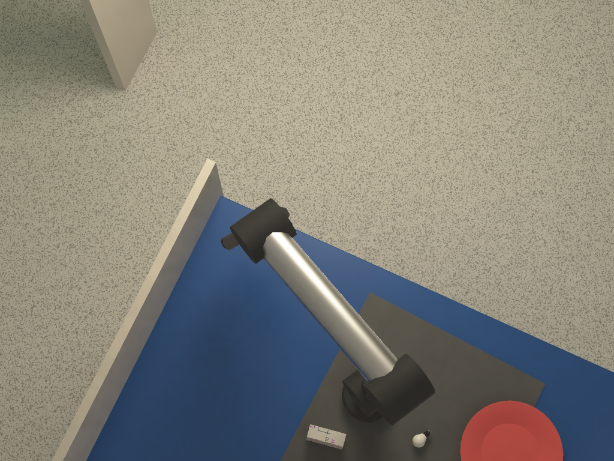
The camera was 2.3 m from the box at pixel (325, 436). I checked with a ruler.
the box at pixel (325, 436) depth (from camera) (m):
2.3
